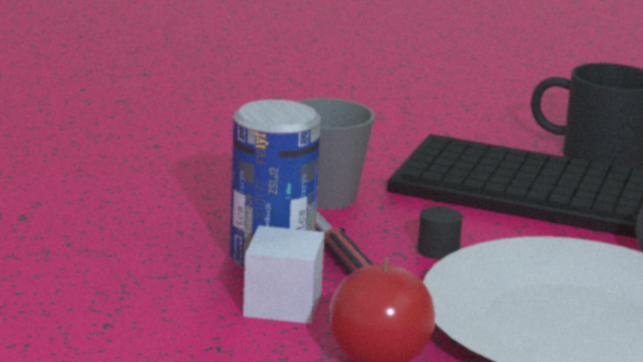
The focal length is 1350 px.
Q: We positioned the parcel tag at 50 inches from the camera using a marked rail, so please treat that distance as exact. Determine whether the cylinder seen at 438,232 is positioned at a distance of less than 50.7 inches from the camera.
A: yes
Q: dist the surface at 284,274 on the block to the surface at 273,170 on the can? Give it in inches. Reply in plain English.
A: The distance from the surface at 284,274 on the block to the surface at 273,170 on the can is 3.3 inches.
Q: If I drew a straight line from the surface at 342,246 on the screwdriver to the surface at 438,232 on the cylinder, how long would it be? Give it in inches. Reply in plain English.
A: The direct distance between the surface at 342,246 on the screwdriver and the surface at 438,232 on the cylinder works out to 3.1 inches.
